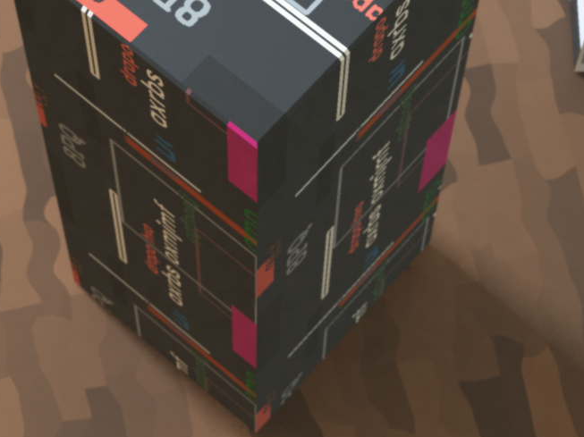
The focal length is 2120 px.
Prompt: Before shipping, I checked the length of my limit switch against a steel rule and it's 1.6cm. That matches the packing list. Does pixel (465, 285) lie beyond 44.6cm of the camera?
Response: Yes

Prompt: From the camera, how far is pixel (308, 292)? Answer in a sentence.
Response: Measured from the camera, pixel (308, 292) is 52.7cm away.

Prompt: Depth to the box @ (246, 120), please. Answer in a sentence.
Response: The camera is separated from the box @ (246, 120) by 41.5cm.

